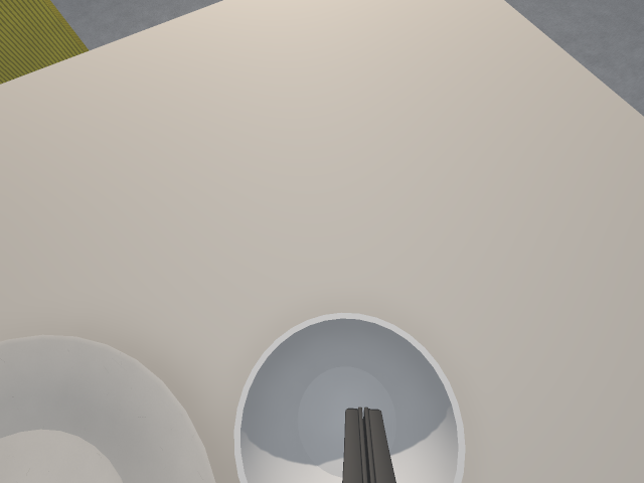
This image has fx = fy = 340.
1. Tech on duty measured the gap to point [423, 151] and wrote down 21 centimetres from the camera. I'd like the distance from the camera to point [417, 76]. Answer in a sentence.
The depth is 23.4 centimetres.
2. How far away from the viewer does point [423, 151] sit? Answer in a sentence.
The camera is 21 centimetres from point [423, 151].
